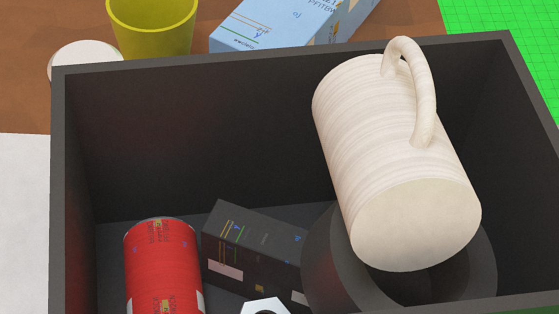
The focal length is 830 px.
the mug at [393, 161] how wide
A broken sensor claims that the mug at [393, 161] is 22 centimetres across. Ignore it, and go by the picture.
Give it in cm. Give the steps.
Depth: about 46.7 cm
Endpoints: (332, 181), (448, 138)
Span in the image = sqrt((448 - 332)^2 + (181 - 138)^2) = 124 px
True span = depth * span in the image / focal length = 46.7 * 124 / 830 = 7.0 cm
